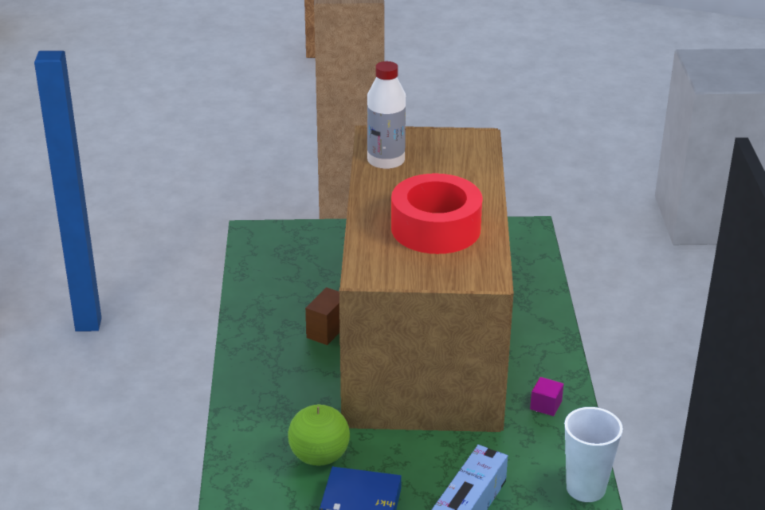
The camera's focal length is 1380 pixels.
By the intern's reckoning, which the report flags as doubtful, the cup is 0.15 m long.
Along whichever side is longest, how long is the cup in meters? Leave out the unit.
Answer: 0.11
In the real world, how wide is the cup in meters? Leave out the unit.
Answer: 0.06
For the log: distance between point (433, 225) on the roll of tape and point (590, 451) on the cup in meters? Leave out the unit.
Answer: 0.33
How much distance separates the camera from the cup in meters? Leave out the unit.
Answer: 1.62
